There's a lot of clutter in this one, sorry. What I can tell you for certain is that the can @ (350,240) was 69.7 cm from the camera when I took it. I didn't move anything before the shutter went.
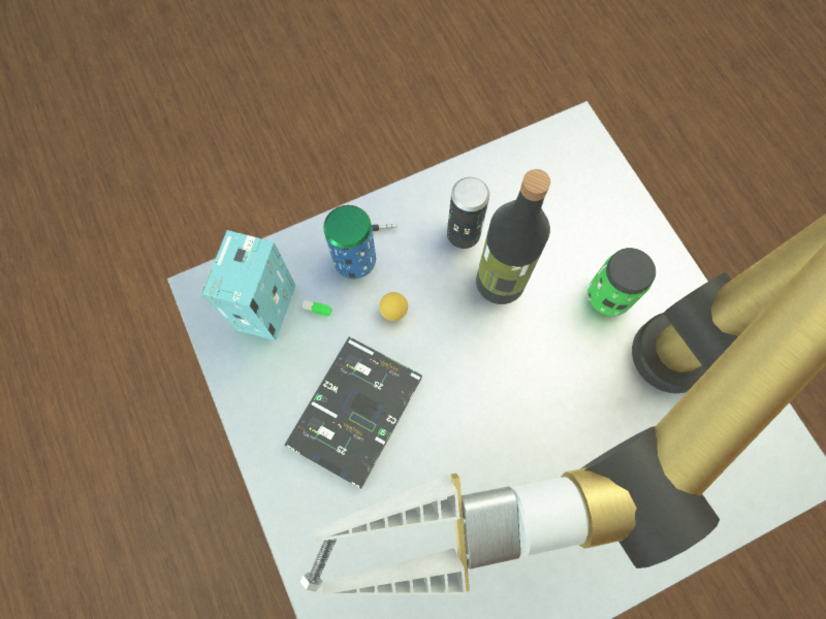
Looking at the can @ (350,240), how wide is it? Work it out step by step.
Depth ≈ 69.7 cm (given)
Endpoints: (328, 247), (373, 236)
Span in the image = √((373 - 328)² + (247 - 236)²) = 46 px
Focal length ≈ 630 px
Actual span = depth × span in the image / focal length = 69.7 × 46 / 630 = 5.1 cm
